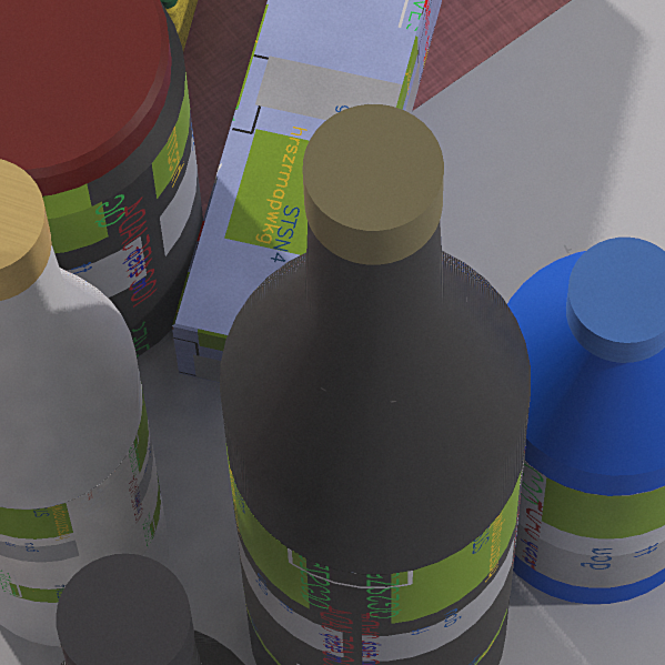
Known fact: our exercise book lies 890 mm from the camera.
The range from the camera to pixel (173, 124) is 919 mm.
